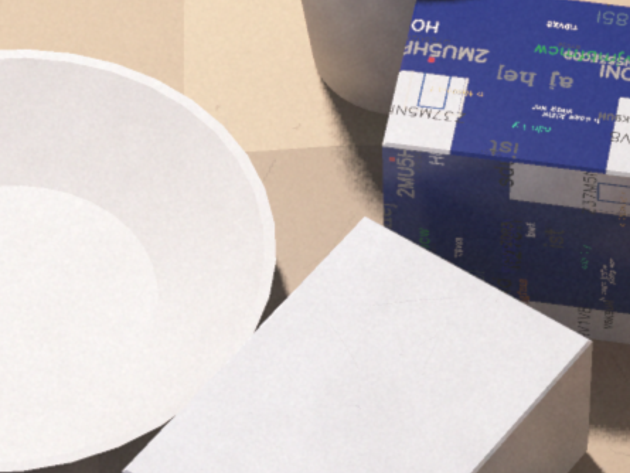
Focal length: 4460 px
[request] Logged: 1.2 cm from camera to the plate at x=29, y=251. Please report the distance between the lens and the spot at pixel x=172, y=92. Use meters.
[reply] roughly 1.21 metres
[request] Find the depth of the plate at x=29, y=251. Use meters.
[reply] I think there's been a mix-up: it looks like 1.2 metres, not 1.2 cm.
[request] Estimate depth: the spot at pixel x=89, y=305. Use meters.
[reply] roughly 1.19 metres
